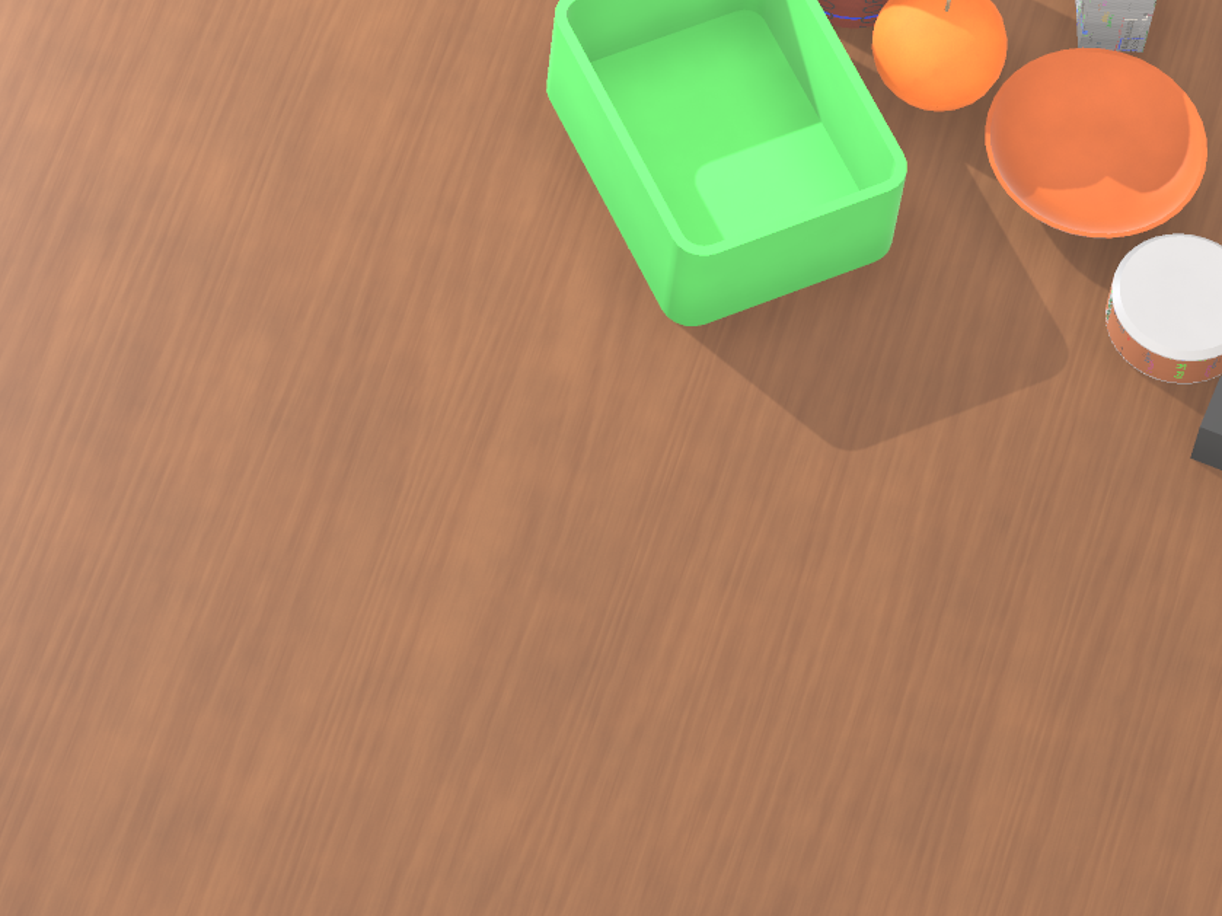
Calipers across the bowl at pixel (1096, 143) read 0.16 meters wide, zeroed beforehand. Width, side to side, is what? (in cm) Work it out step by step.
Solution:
Real size = 16.0 cm, as given
There's nothing to calculate: the width is 16.0 cm.
